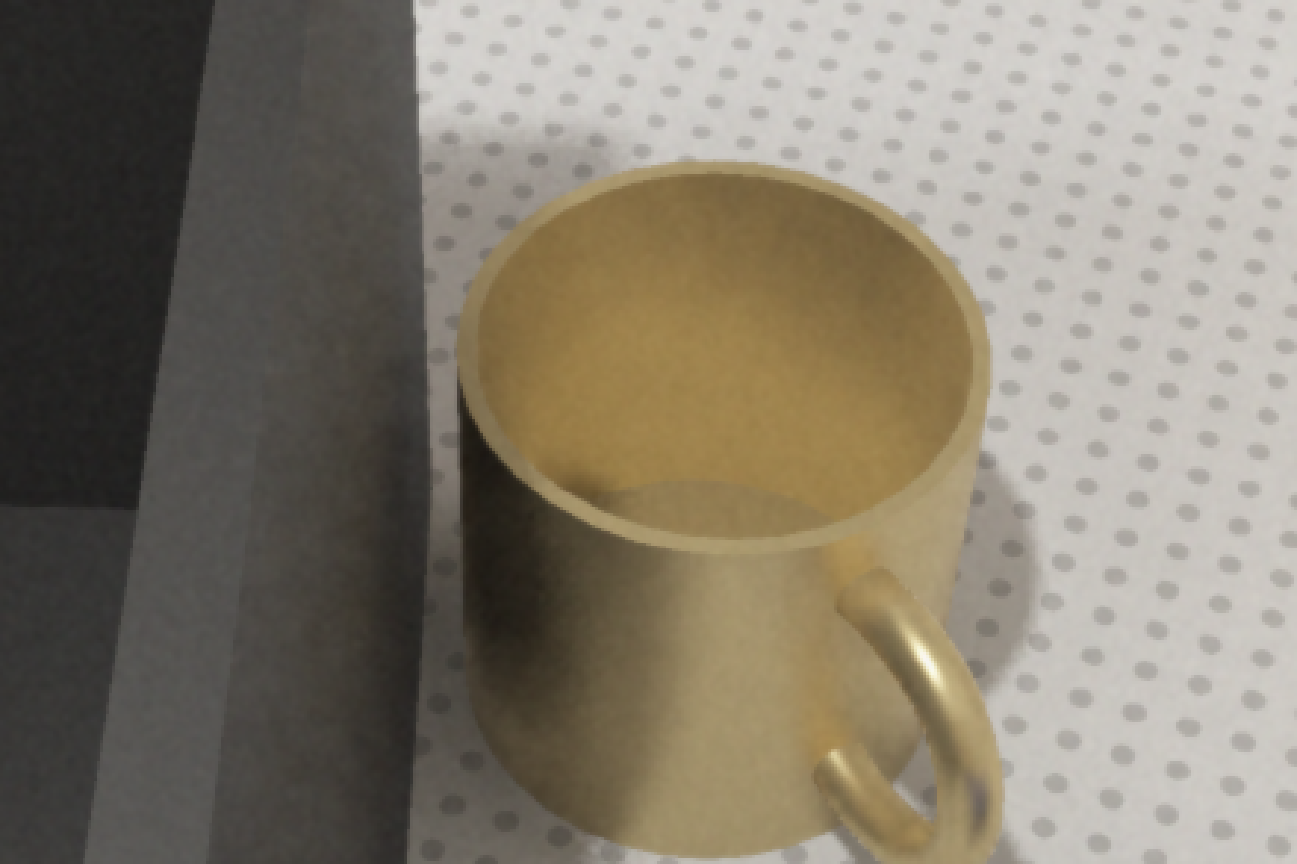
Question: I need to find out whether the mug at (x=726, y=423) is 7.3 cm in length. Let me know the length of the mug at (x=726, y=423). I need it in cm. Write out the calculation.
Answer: Depth ≈ 47.5 cm
Opposite edges: (718, 160), (737, 855)
Span in pixels = √((737 - 718)² + (855 - 160)²) = 695 px
Focal length ≈ 2910 px
Physical span = depth × span in pixels / focal length = 47.5 × 695 / 2910 = 11.3 cm
